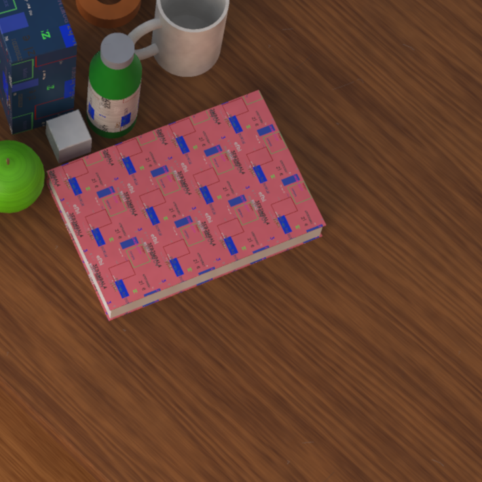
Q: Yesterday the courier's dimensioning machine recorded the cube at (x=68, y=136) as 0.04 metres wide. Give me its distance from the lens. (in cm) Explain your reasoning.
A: Real size = 4.0 cm (as stated)
Endpoints: (50, 143), (87, 129)
Size in pixels = sqrt((87 - 50)^2 + (143 - 129)^2) = 40 px
Focal length: about 2290 px
Depth = focal length * real size / size in pixels = 2290 * 4.0 / 40 = 229.0 cm
